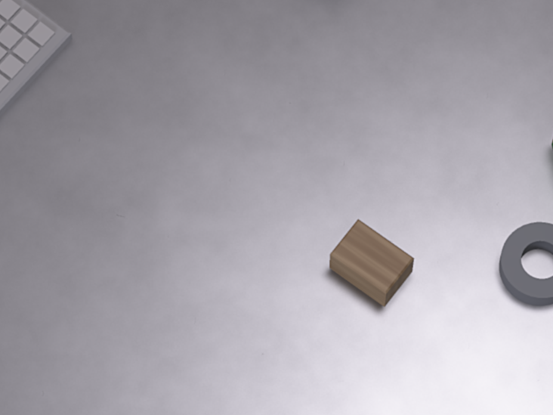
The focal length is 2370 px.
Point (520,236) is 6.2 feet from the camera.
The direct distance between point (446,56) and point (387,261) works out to 0.7 feet.
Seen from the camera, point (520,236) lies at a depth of 6.2 feet.
